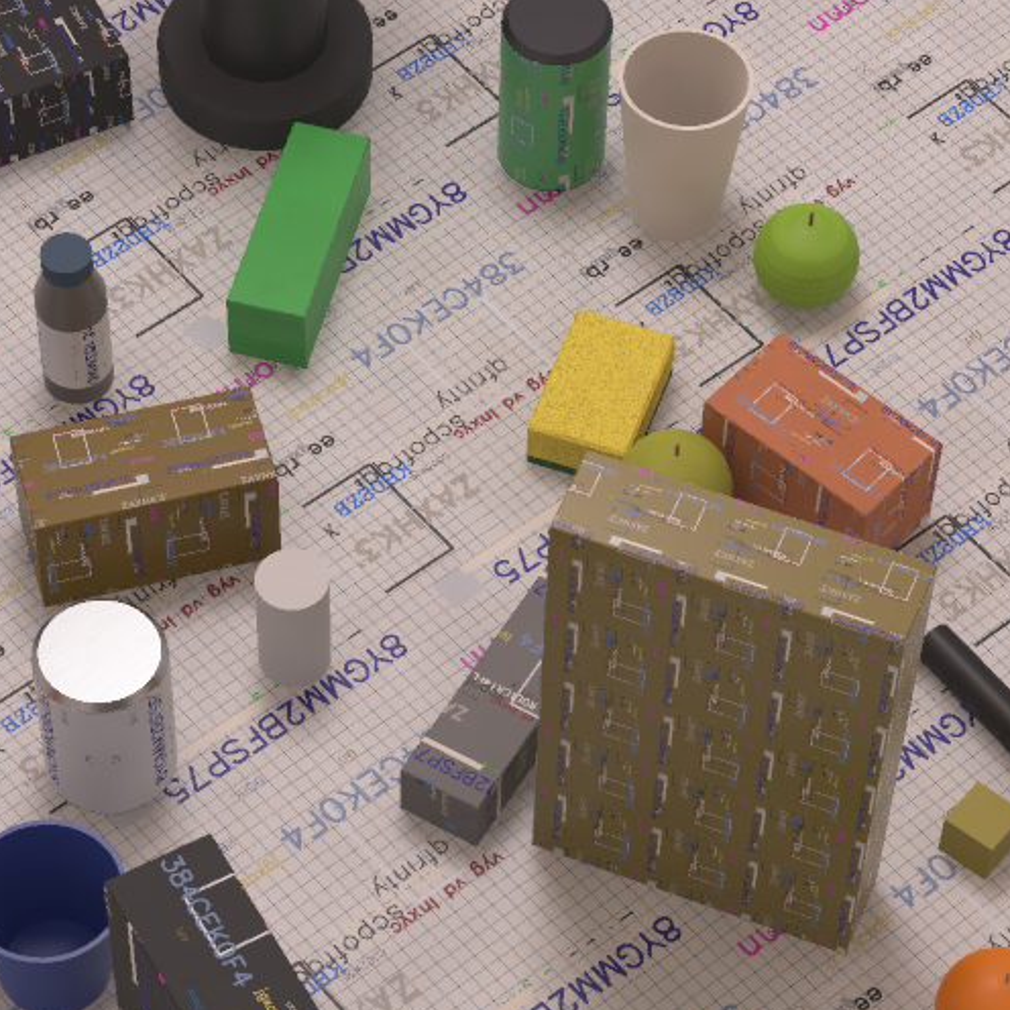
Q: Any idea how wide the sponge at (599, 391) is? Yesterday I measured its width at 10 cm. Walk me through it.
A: True span ≈ 10.0 cm, as given
So the width is 10.0 cm.
